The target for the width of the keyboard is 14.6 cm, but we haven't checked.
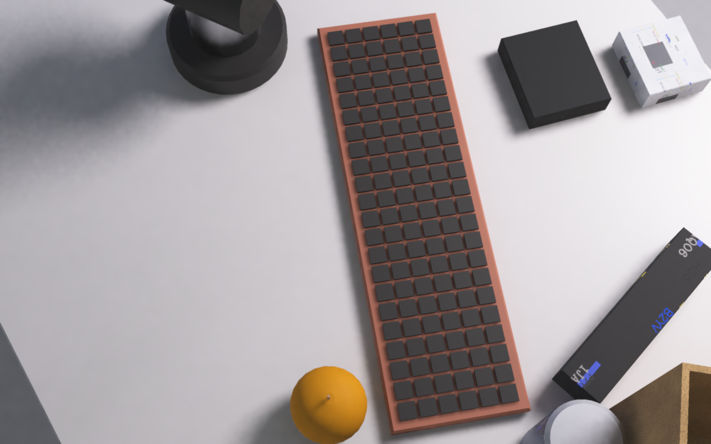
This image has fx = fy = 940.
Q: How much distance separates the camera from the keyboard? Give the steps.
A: Real size: about 13.0 cm
Edges: (353, 232), (482, 209)
Apparent size = sqrt((482 - 353)^2 + (232 - 209)^2) = 131 px
Distance from the camera = focal length * real size / apparent size = 940 * 13.0 / 131 = 93.3 cm
